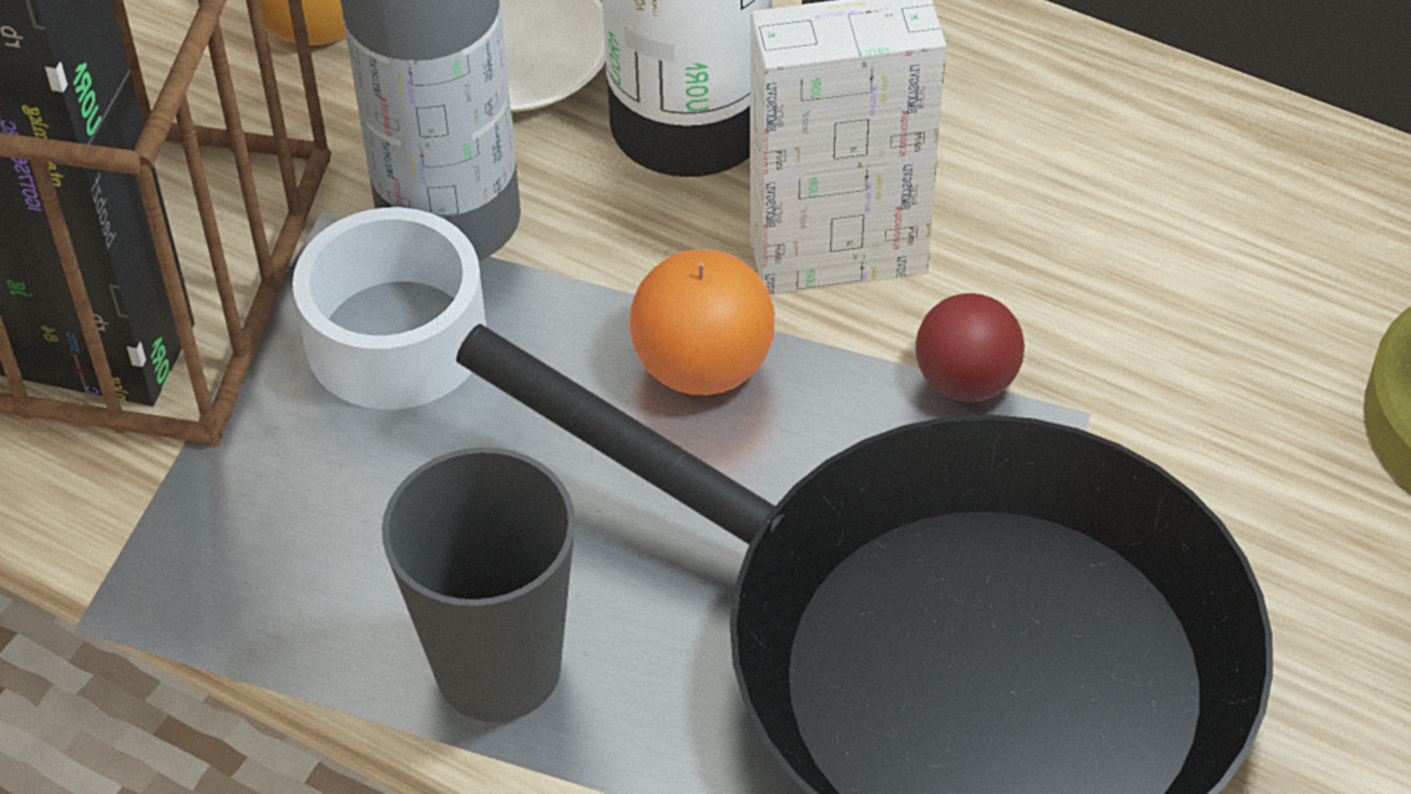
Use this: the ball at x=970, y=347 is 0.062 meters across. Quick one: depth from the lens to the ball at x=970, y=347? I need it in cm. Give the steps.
True size = 6.2 cm (your figure)
Opposite edges: (915, 347), (1023, 347)
Size in the image = 1023 − 915 = 108 px
Focal length ≈ 2610 px
Distance = focal length × true size / size in the image = 2610 × 6.2 / 108 = 149.8 cm
